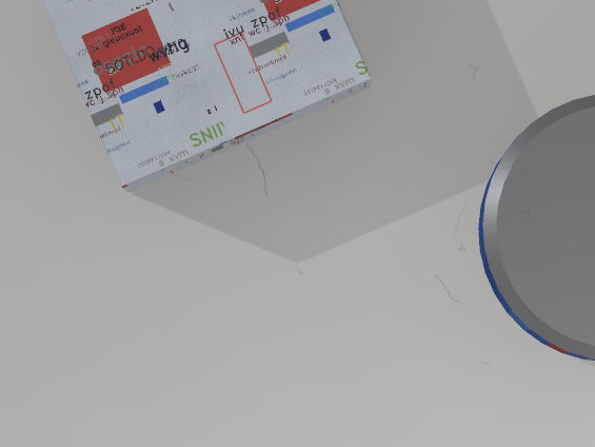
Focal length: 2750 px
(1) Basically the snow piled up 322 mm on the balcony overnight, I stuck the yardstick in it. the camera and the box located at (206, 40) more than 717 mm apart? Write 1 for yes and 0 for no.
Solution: 1
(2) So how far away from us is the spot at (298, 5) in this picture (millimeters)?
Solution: 876 mm.
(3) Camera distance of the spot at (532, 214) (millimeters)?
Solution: 865 mm.
